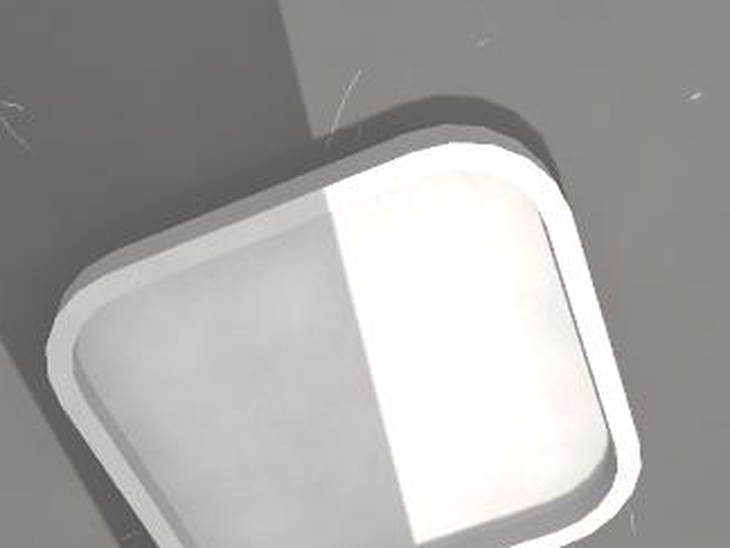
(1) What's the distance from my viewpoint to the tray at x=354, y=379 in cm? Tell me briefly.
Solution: About 23.2 cm.
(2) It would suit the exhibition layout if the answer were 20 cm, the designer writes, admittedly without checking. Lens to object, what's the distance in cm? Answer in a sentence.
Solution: The depth is 23.2 cm.
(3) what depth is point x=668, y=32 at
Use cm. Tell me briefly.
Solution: About 20.1 cm.
